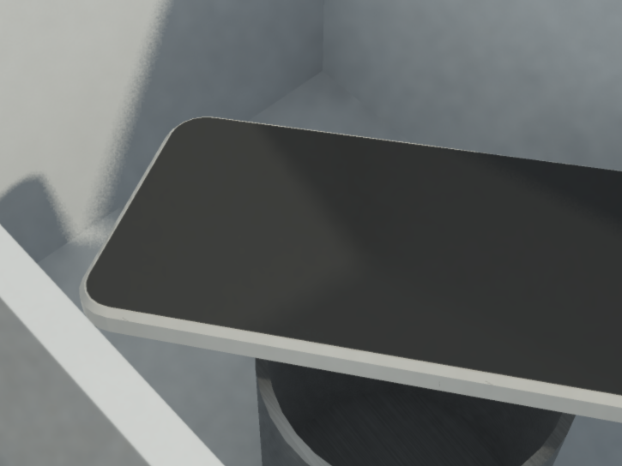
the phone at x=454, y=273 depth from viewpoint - 26.9 cm
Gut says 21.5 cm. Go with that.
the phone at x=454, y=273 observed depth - 26.9 cm
